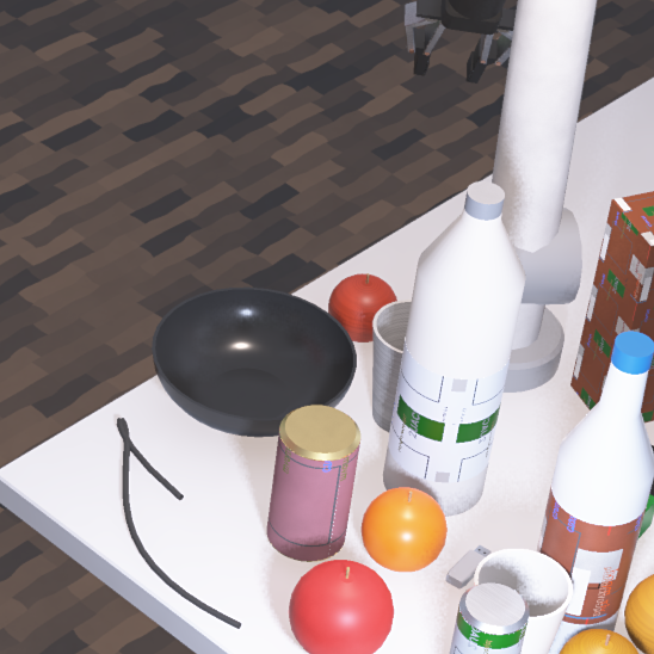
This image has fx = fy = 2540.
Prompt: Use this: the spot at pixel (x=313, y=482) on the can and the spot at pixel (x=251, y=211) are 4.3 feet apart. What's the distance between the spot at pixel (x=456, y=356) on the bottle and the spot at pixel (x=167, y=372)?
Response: about 0.7 feet

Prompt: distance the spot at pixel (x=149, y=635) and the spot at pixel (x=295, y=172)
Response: about 2.4 feet

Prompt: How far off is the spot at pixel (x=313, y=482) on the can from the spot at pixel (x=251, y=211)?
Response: 4.3 feet

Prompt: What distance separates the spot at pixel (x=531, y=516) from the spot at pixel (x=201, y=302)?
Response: about 0.8 feet

